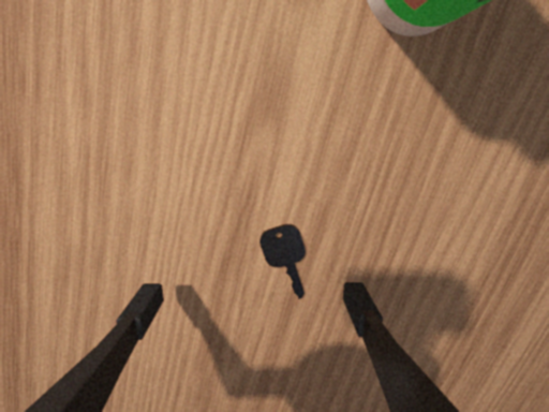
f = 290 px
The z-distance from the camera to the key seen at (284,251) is 17 centimeters.
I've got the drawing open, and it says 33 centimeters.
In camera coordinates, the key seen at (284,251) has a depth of 33 centimeters.
